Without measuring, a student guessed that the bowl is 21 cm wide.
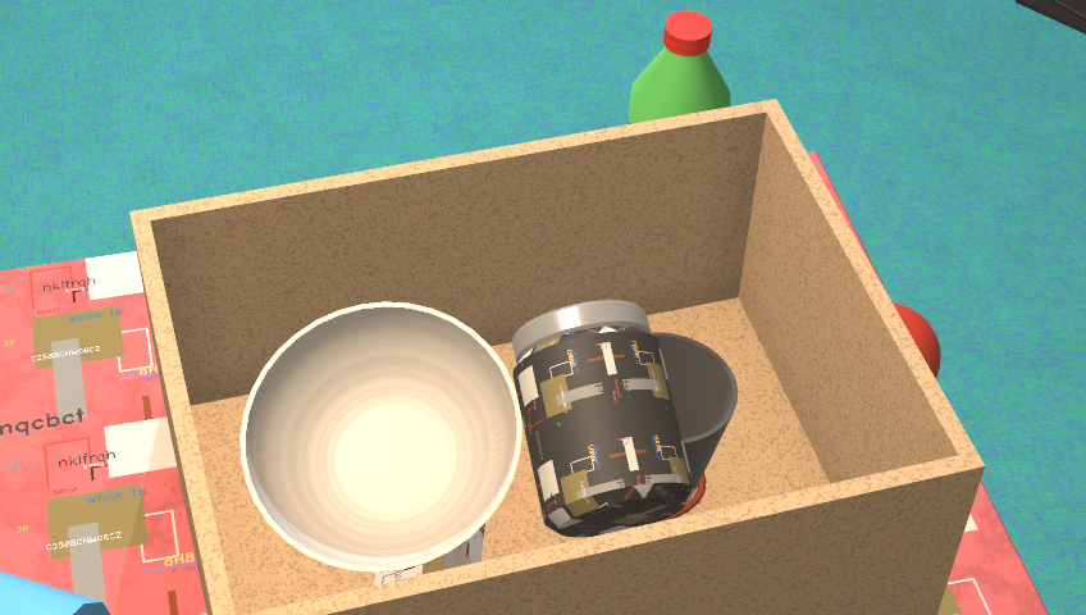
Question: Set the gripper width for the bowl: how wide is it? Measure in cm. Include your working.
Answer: Distance from the camera: about 103.0 cm
Opposite edges: (281, 536), (480, 337)
Apparent span = sqrt((480 - 281)^2 + (536 - 337)^2) = 281 px
Focal length: about 1890 px
Physical span = distance from the camera * apparent span / focal length = 103.0 * 281 / 1890 = 15.3 cm
